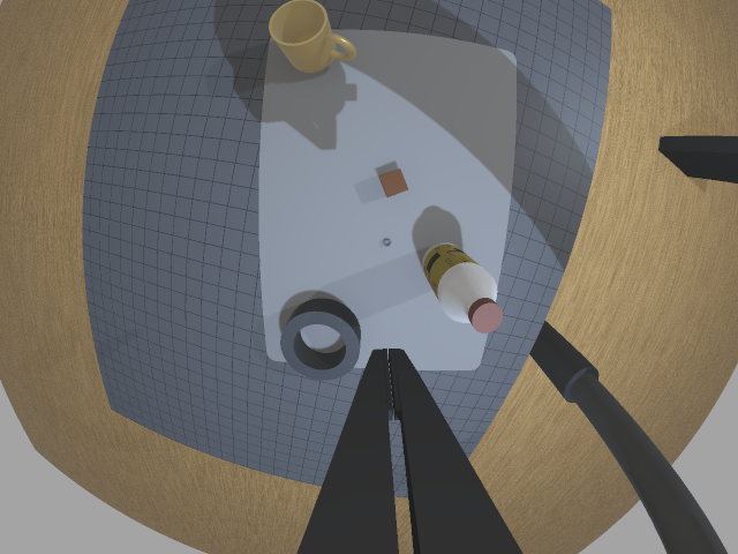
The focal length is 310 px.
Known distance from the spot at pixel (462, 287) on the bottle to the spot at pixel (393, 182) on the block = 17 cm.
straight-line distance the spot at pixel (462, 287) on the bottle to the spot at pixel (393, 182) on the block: 17 cm
